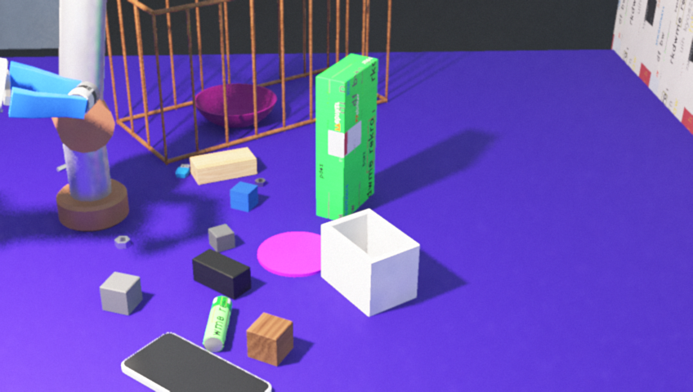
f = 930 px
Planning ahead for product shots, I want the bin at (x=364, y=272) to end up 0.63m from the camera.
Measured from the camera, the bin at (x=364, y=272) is 0.988m away.
